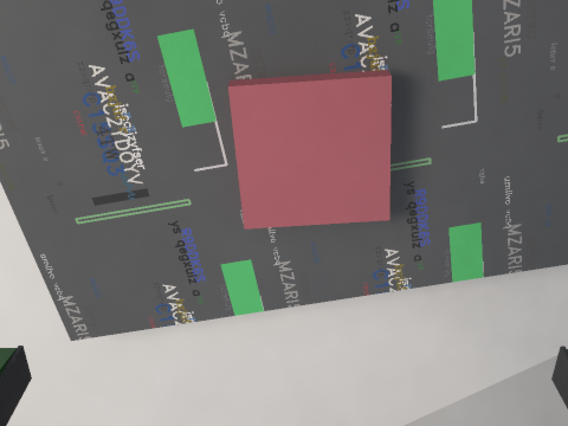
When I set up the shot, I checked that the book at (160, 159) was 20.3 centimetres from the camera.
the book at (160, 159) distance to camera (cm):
20.3
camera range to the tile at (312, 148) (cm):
19.4
